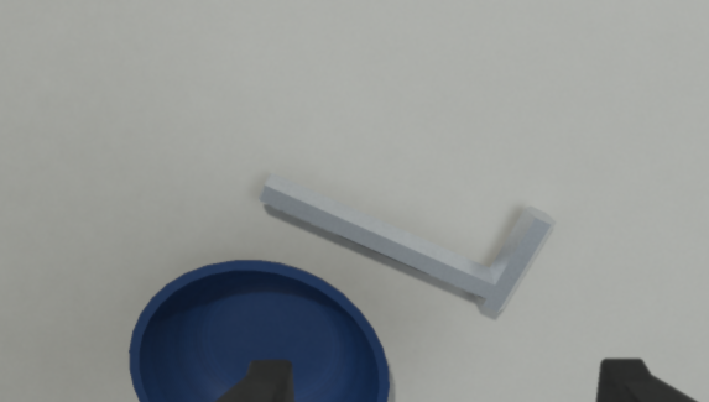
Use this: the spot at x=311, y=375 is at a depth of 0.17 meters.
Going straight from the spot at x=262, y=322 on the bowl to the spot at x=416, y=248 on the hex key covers 0.04 meters.
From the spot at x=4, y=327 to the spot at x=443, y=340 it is 0.11 meters.
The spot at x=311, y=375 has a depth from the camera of 0.17 meters.
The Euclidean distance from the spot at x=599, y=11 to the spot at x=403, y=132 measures 0.05 meters.
